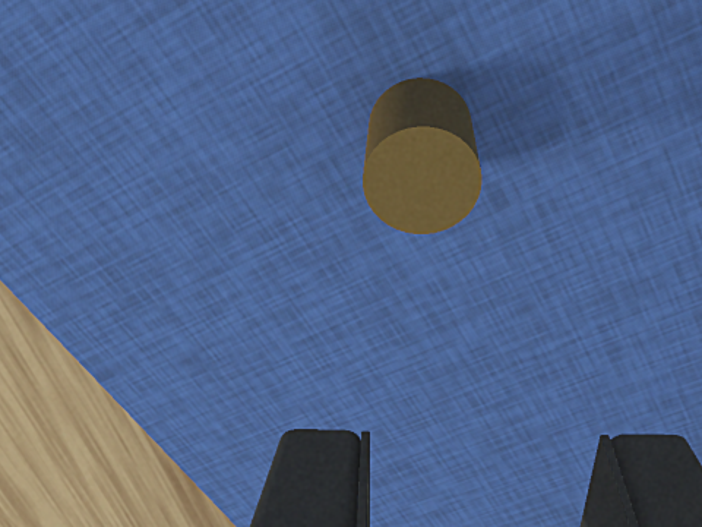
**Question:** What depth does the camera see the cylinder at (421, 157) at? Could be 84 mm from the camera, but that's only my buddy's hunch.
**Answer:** approximately 158 mm

